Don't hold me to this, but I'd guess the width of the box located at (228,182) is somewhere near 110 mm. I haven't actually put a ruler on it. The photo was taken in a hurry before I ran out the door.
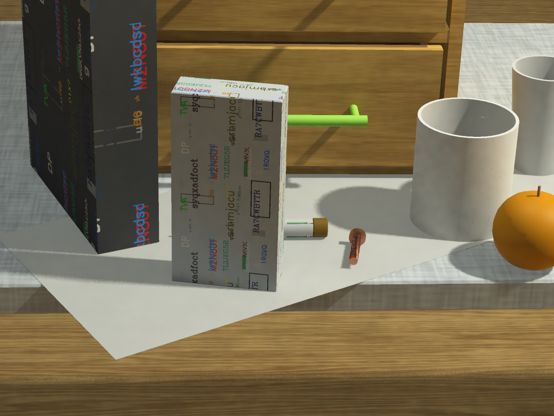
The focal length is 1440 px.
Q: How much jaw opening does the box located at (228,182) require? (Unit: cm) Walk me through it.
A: Distance from the camera ≈ 118.5 cm
Opposite edges: (171, 182), (284, 185)
Size in pixels = √((284 - 171)² + (185 - 182)²) = 113 px
True size = distance from the camera · size in pixels / focal length = 118.5 · 113 / 1440 = 9.3 cm
